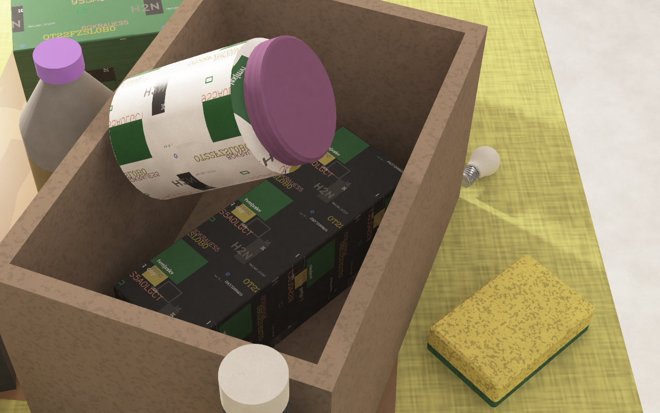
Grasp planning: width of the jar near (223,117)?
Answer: 7.6cm.
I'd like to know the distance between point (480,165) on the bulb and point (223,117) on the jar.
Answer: 30.7cm.
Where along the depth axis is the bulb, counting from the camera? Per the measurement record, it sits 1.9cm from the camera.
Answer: 1.9cm can't be right. It looks like about 81.4cm.
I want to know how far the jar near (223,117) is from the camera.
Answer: 56.4cm.
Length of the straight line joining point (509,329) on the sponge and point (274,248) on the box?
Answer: 17cm.
